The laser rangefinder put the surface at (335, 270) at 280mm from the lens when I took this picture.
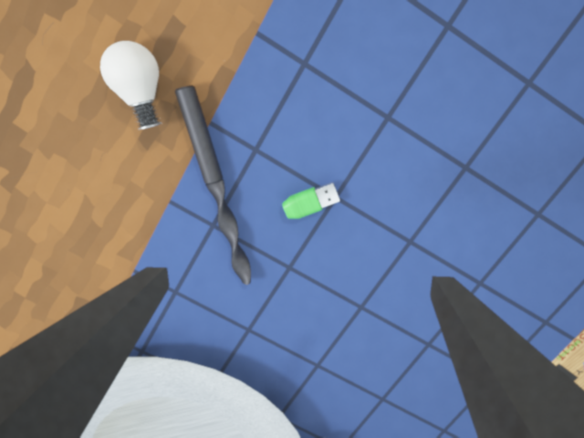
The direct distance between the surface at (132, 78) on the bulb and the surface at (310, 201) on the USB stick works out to 118mm.
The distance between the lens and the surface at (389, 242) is 271mm.
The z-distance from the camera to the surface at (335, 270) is 280mm.
